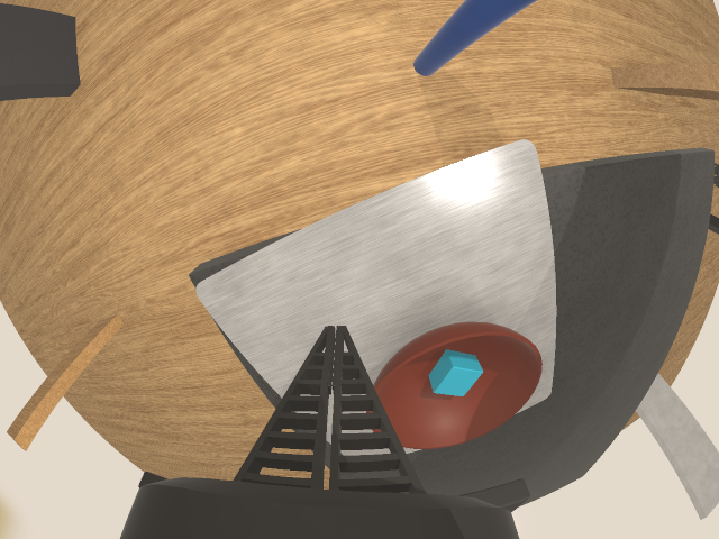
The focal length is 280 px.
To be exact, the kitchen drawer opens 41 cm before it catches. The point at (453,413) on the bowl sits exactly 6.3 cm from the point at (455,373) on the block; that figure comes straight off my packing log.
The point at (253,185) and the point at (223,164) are 13.4 cm apart.
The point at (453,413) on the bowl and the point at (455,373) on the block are 6.3 cm apart.
